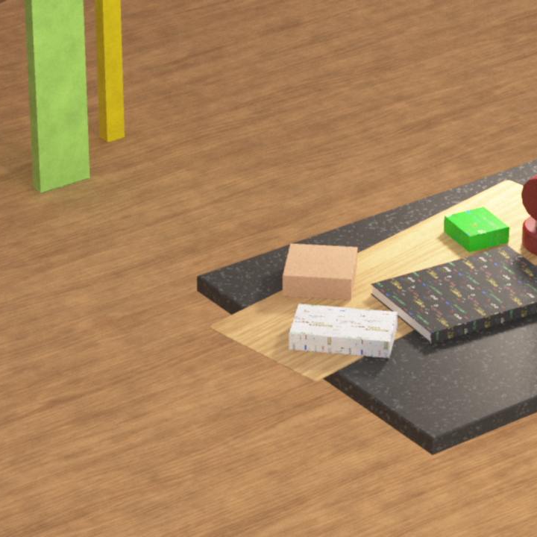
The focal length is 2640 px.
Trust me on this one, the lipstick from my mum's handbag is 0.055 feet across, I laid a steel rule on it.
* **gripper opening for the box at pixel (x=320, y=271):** 0.3 feet
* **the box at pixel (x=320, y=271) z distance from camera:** 12.6 feet
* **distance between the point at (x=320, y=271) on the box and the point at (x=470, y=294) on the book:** 0.7 feet
